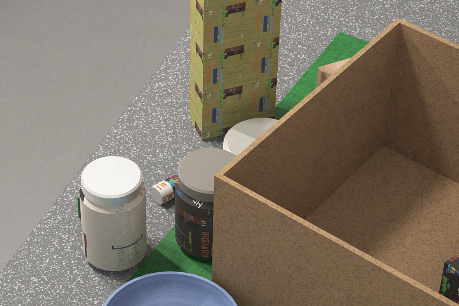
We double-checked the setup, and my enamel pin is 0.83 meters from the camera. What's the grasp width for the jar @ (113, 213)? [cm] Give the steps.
Distance from the camera ≈ 133.0 cm
Opposite edges: (81, 214), (145, 212)
Size in pixels = √((145 − 81)² + (214 − 212)²) = 64 px
Focal length ≈ 1380 px
Physical size = distance from the camera × size in pixels / focal length = 133.0 × 64 / 1380 = 6.2 cm
